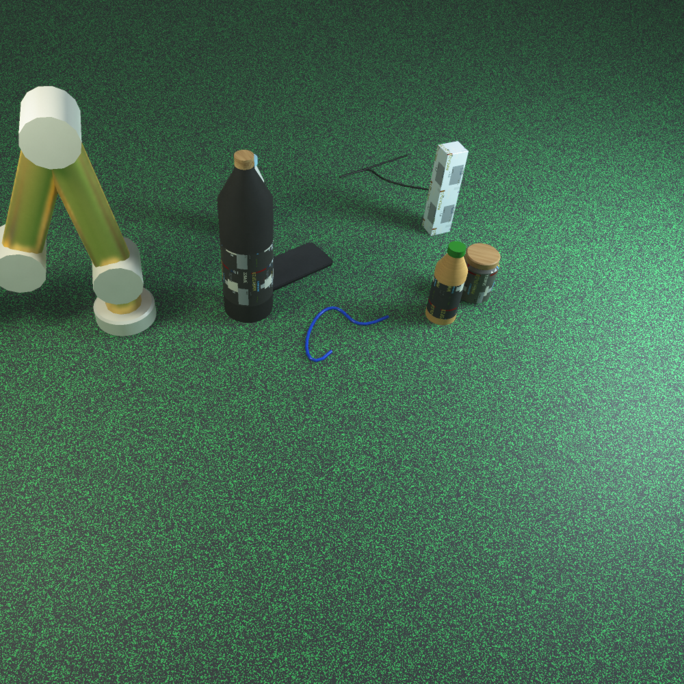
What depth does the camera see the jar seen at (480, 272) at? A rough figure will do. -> ~1.25 metres
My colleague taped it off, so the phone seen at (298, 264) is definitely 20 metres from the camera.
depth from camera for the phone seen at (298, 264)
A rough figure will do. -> 20 metres can't be right. It looks like about 1.34 metres.
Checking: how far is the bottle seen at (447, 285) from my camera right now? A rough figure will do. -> ~1.2 metres
